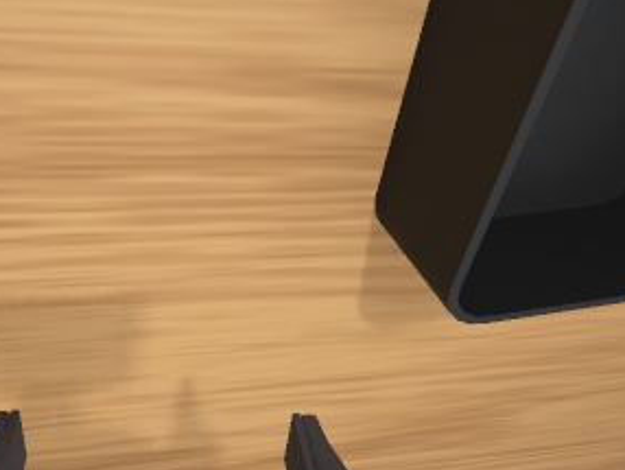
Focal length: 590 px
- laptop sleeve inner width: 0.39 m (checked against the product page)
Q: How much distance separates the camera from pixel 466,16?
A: 0.202 m
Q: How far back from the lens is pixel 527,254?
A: 0.278 m
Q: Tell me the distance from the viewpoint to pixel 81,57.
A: 0.179 m
